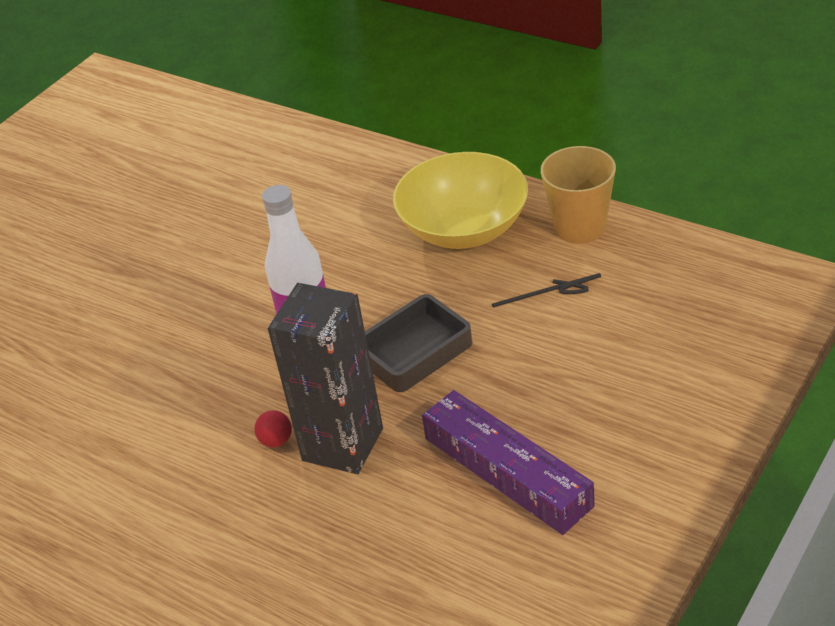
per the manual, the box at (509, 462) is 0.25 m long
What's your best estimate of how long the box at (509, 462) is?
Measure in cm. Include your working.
Physical size = 25.0 cm (as stated)
No estimate is needed, so the answer is 25.0 cm.
